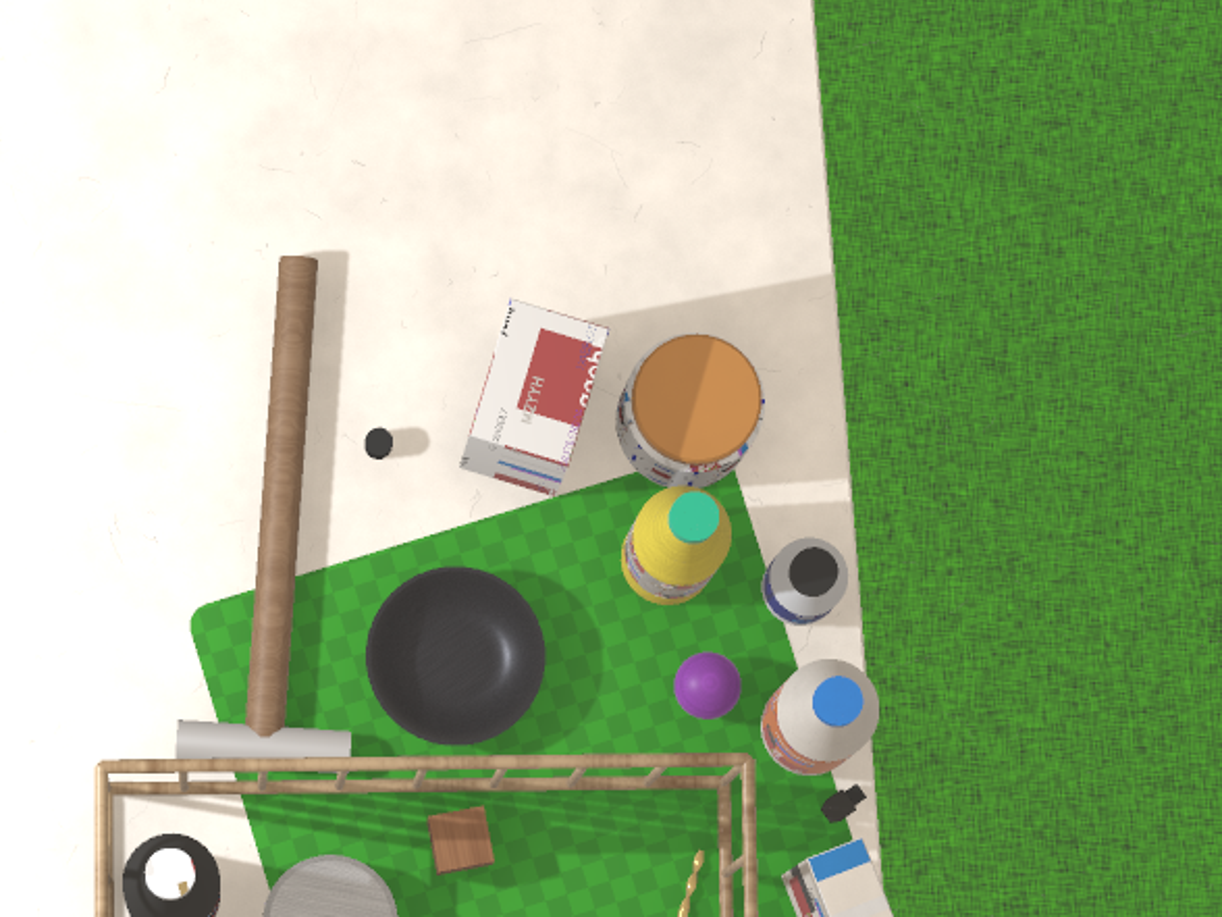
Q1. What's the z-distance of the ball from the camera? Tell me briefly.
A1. 3.91 meters or so.

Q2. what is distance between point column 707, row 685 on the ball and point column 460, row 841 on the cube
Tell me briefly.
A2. Estimated: 0.18 meters.

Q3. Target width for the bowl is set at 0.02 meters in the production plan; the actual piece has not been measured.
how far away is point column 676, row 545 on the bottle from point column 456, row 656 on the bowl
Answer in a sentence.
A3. That's roughly 0.23 meters.

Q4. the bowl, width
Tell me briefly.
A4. About 0.11 meters.

